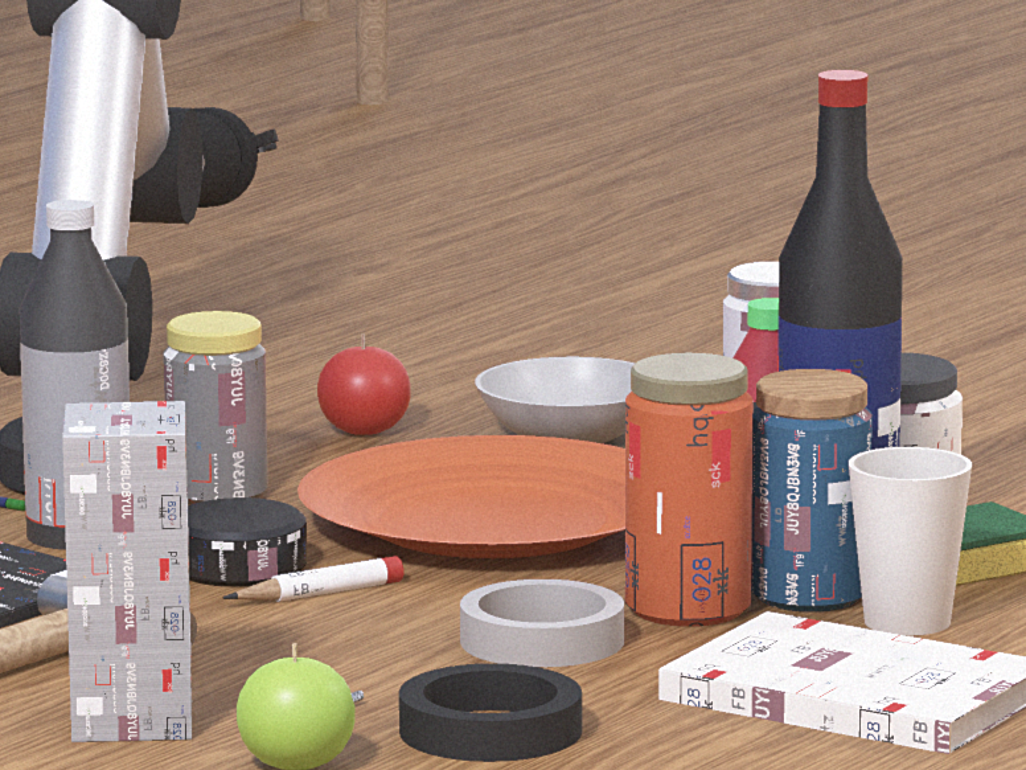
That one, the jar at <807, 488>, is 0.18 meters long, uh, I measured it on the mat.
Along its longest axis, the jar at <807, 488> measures 0.18 meters.
